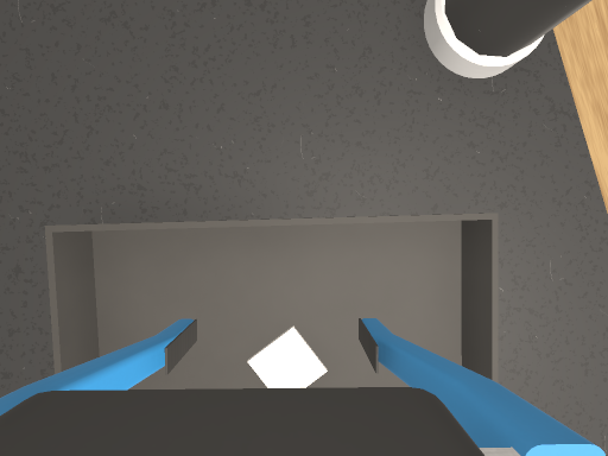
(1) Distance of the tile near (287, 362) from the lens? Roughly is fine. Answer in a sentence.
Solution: Along the camera's viewing axis, the tile near (287, 362) is 21 centimeters out.
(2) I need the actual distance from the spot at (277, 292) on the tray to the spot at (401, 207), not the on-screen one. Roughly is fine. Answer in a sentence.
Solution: Measured point to point, the spot at (277, 292) on the tray and the spot at (401, 207) are 12 centimeters apart.
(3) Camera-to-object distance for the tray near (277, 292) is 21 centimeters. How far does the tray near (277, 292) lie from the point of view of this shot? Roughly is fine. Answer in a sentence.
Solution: In camera coordinates, the tray near (277, 292) has a depth of 21 centimeters.
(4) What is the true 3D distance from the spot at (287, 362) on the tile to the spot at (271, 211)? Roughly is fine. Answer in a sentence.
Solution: As the crow flies, the spot at (287, 362) on the tile to the spot at (271, 211) is 12 centimeters.
